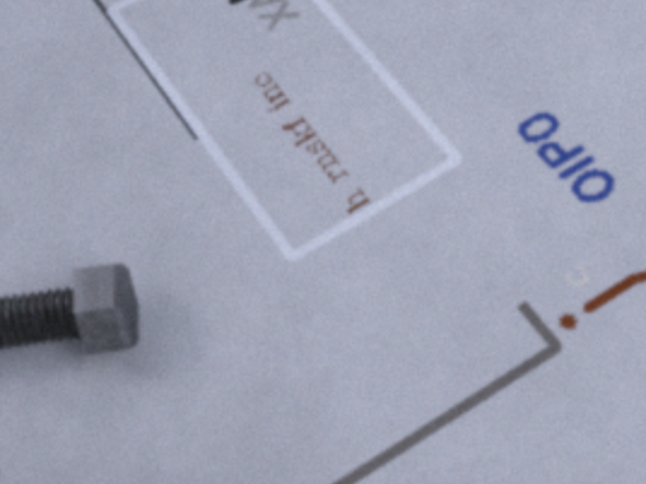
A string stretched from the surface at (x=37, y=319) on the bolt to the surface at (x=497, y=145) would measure 7.6 centimetres.
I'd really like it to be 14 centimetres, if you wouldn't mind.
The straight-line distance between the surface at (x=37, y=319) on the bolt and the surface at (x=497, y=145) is 7.6 centimetres.
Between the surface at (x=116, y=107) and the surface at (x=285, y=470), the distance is 7.2 centimetres.
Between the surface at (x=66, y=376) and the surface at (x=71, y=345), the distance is 0.5 centimetres.
